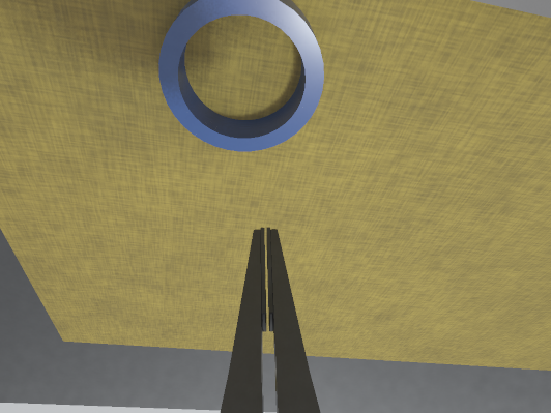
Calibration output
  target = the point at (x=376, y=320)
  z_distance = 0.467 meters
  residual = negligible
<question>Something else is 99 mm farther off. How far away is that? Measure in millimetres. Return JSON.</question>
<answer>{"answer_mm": 566}</answer>
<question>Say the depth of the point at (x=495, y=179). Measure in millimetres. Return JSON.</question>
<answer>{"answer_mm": 288}</answer>
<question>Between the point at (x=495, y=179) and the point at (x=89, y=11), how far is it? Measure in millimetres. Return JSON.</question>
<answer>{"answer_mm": 328}</answer>
